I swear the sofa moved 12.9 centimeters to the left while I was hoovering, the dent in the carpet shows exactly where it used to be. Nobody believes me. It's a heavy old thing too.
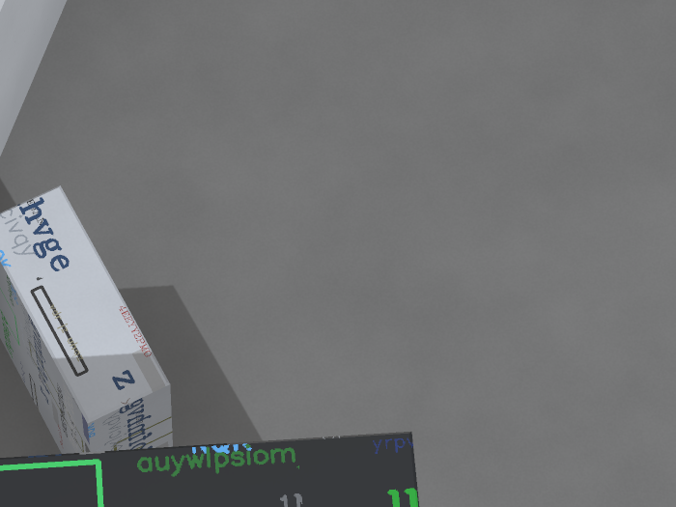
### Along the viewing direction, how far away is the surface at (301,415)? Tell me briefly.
The z-distance from the camera to the surface at (301,415) is 104.1 centimeters.

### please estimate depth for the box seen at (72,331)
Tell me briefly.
The box seen at (72,331) is at a depth of 96.1 centimeters.

